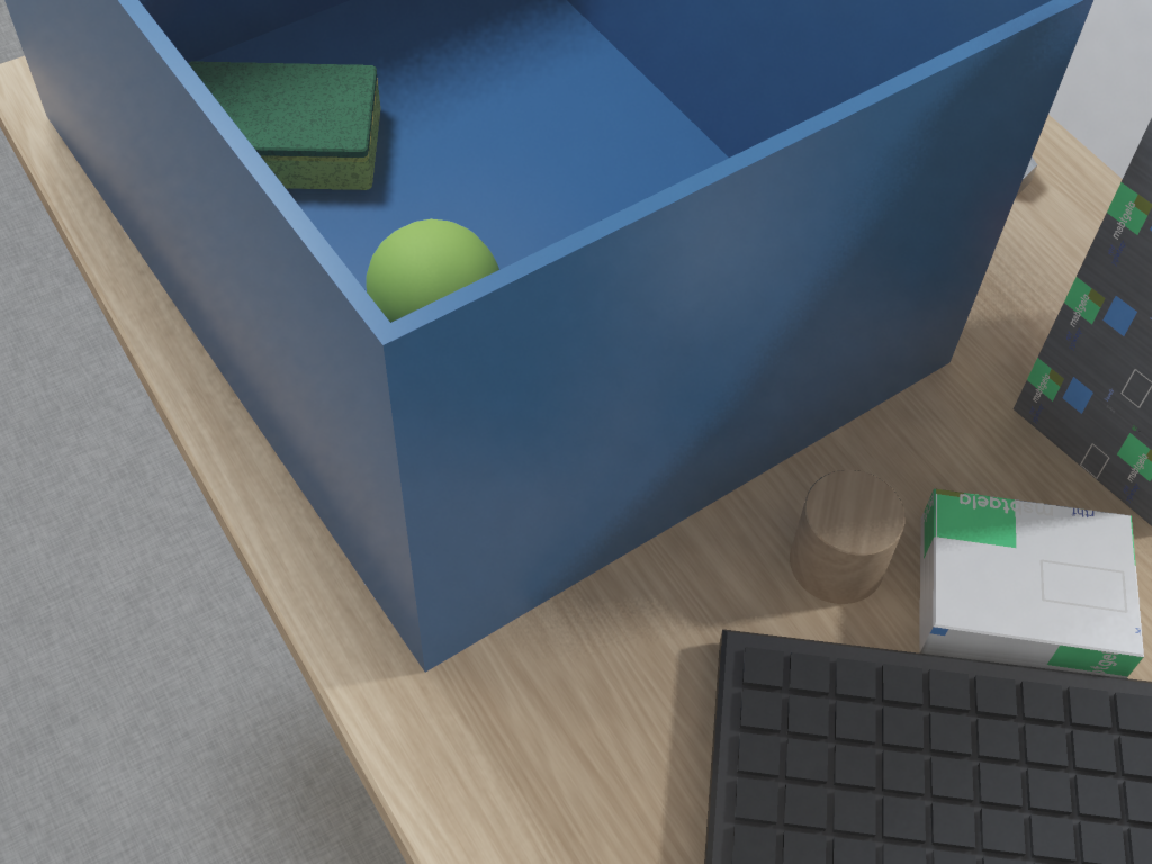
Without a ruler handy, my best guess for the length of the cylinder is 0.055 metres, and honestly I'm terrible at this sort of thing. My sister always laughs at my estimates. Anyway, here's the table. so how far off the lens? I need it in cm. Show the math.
True size: about 5.8 cm
Edge pixels: (825, 600), (867, 474)
Size in the image = sqrt((867 - 825)^2 + (600 - 474)^2) = 133 px
Focal length: about 1430 px
Distance = focal length * true size / size in the image = 1430 * 5.8 / 133 = 62.4 cm
